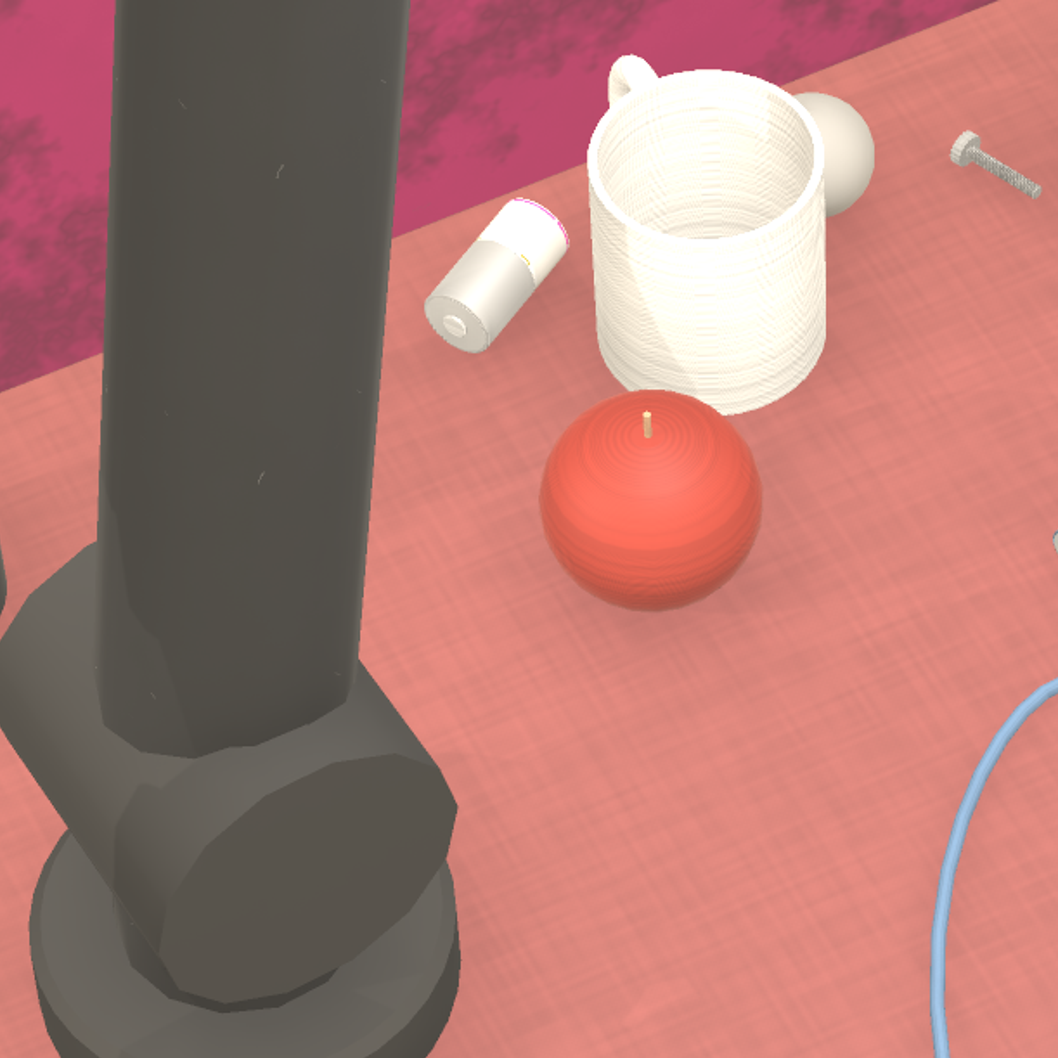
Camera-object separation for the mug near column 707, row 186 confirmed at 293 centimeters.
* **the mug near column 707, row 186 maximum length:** 14 centimeters
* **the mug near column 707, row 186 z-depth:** 293 centimeters
